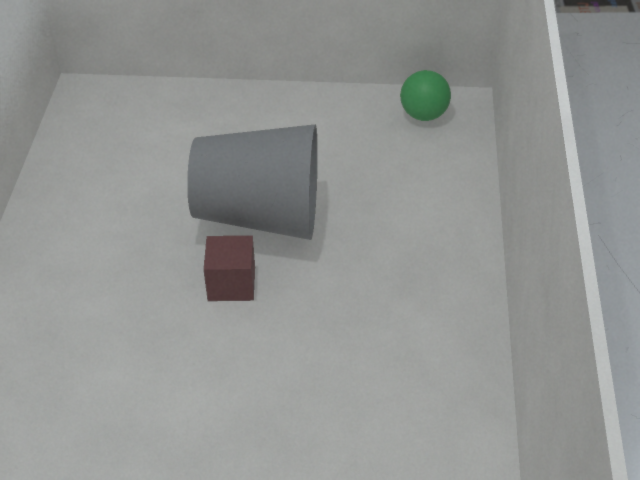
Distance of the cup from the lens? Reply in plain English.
Measured from the camera, the cup is 74.8 centimetres away.
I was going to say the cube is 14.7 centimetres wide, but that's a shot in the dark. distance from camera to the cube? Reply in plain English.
The distance from the camera to the cube is 73.6 centimetres.
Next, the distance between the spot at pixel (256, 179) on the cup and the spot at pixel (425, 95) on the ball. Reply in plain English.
The segment joining the spot at pixel (256, 179) on the cup and the spot at pixel (425, 95) on the ball has a length of 19.6 centimetres.
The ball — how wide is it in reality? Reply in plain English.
Width-wise, the ball comes in at 4.2 centimetres.
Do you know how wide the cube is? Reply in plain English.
The physical width of the cube comes out to 3.6 centimetres.
